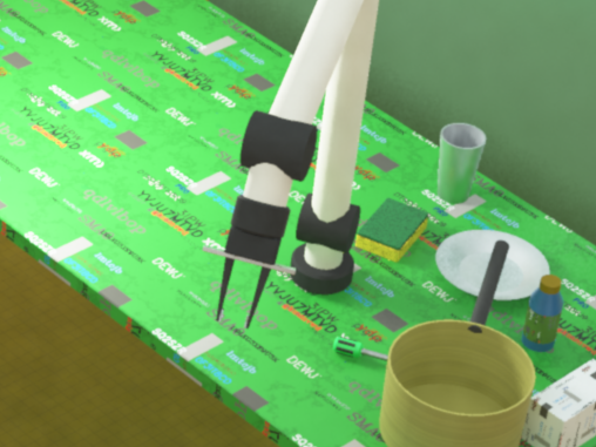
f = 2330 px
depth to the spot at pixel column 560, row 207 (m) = 4.09
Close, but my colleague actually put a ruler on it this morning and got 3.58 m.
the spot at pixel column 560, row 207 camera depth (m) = 3.58
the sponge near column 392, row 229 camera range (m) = 3.08
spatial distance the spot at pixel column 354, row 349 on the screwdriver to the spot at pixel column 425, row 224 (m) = 0.3
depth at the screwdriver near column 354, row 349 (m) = 2.89
